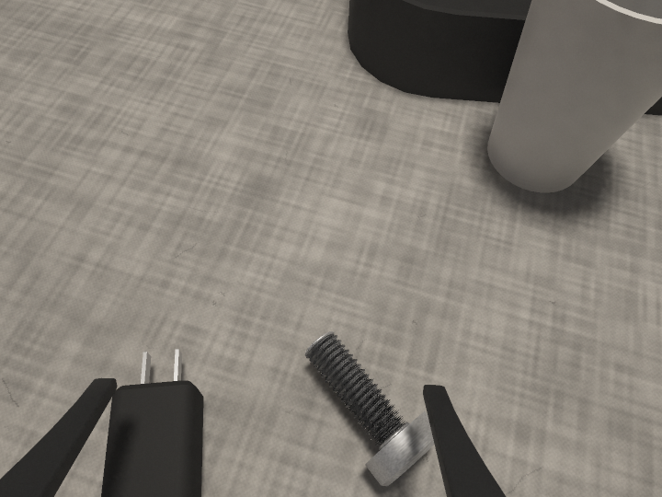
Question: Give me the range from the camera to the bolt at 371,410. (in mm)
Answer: About 192 mm from the camera.

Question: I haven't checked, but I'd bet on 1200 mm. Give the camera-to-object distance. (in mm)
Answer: Looks like 192 mm.

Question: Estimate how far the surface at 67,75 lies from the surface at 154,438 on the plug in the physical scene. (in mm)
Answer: About 231 mm.

